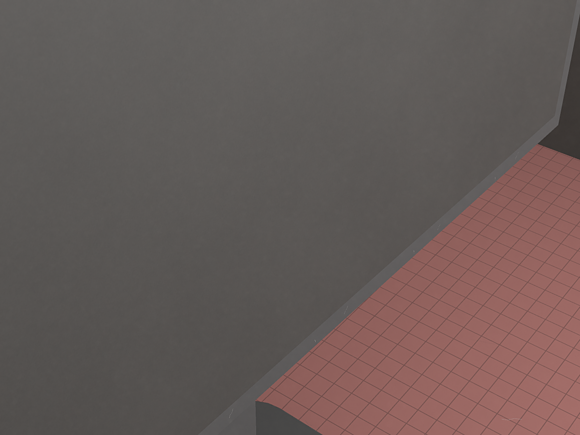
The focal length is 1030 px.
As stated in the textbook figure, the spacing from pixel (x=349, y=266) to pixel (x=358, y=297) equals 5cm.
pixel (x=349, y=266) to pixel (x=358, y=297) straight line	5cm
